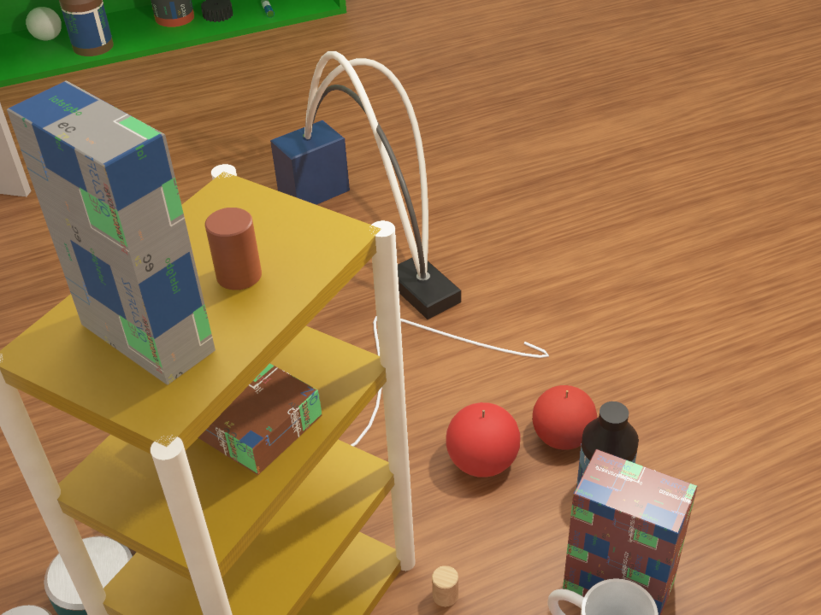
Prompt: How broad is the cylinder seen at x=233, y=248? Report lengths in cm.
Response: 3

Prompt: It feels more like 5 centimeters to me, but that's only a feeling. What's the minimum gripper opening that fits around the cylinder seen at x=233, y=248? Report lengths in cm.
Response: 3

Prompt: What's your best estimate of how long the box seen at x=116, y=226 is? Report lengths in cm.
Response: 19

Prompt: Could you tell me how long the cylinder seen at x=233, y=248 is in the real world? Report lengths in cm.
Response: 6

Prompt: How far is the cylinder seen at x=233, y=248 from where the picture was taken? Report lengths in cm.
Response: 71

